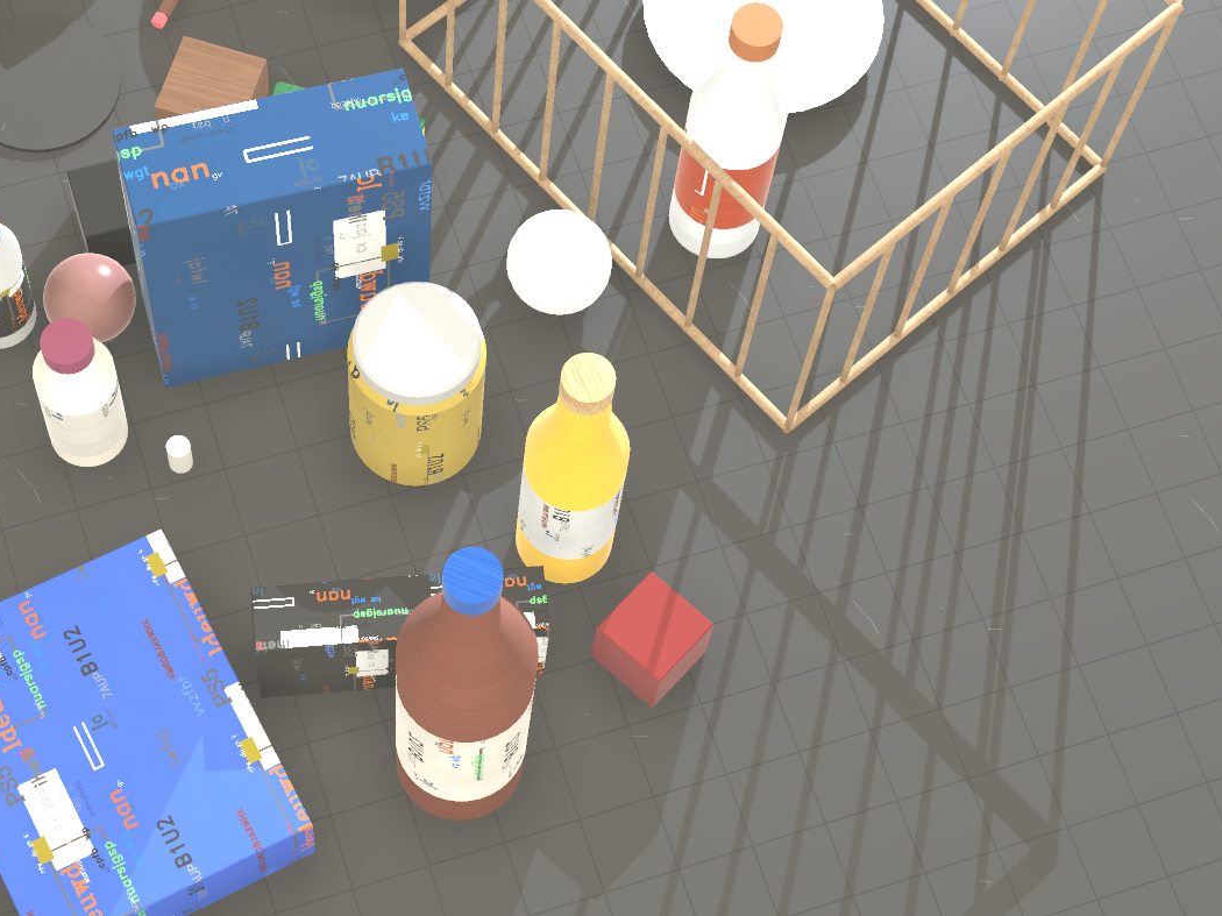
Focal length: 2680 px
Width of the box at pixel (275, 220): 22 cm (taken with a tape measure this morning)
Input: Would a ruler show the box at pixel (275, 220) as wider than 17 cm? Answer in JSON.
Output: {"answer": true}
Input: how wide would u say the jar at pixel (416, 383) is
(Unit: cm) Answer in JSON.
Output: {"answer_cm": 10}
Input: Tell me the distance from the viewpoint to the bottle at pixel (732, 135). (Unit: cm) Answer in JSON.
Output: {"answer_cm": 206}
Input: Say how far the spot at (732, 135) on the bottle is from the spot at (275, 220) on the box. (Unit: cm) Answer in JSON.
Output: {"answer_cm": 36}
